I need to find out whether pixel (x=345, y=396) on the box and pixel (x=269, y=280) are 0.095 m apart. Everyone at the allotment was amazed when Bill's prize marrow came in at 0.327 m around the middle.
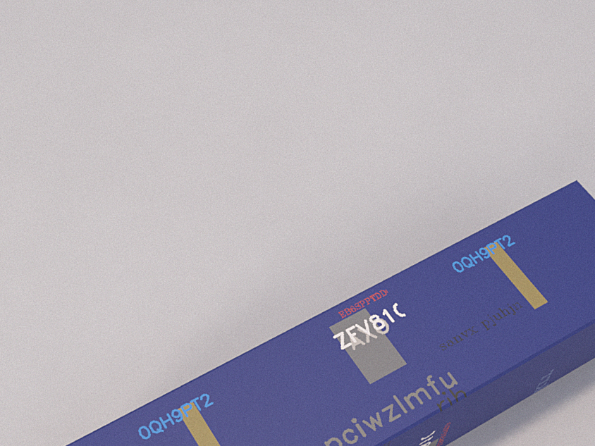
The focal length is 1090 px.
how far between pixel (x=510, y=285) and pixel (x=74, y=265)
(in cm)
14.1
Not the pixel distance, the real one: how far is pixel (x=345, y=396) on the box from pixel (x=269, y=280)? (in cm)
7.1
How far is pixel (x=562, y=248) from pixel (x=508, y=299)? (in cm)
2.6
